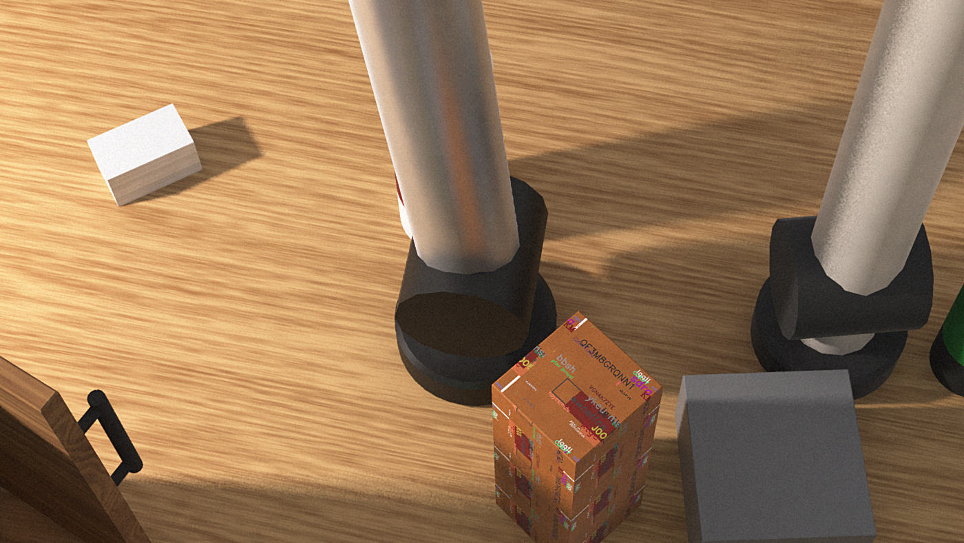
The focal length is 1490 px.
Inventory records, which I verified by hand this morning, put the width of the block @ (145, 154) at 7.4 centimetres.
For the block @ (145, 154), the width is 7.4 centimetres.
